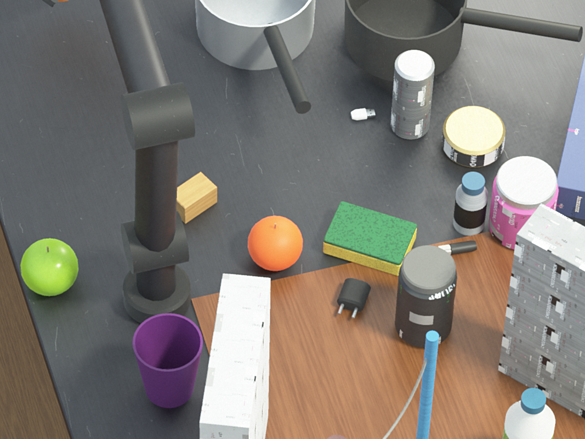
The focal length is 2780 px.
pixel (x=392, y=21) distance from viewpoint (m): 3.9
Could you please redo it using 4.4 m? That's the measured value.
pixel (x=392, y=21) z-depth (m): 4.4
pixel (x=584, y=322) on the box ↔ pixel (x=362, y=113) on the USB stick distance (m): 0.6
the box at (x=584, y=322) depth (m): 3.8
